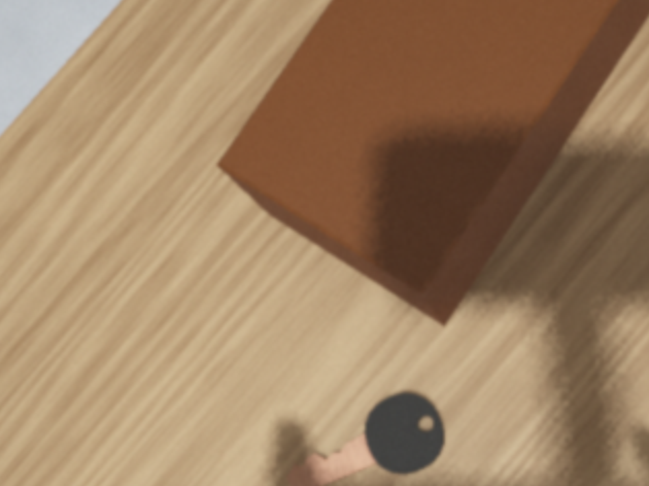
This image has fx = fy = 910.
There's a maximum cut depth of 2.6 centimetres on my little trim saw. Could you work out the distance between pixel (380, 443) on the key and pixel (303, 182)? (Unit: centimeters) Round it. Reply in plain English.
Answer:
Roughly 7 centimetres in a straight line.
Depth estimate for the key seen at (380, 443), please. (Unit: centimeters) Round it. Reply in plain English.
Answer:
It's 22 centimetres away.
